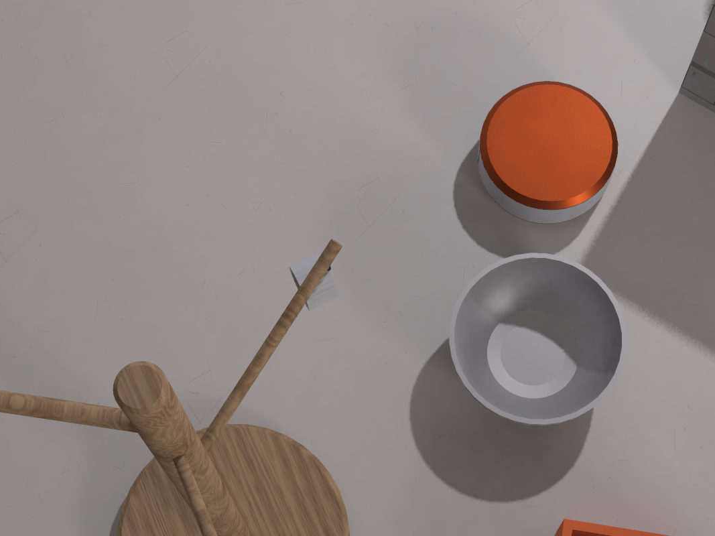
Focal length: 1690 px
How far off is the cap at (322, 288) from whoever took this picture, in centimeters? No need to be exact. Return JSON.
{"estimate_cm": 79}
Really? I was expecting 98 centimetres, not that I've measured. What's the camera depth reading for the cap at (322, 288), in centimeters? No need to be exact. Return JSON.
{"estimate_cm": 79}
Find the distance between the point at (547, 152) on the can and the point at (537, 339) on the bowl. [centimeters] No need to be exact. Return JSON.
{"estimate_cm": 11}
